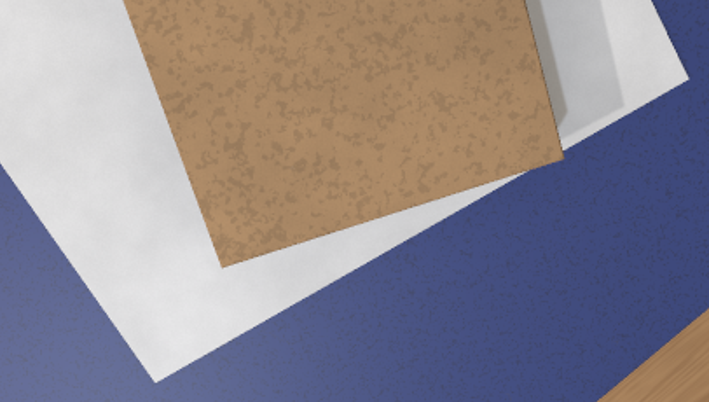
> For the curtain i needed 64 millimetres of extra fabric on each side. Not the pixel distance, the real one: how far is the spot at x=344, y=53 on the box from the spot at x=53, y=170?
It's about 140 millimetres.
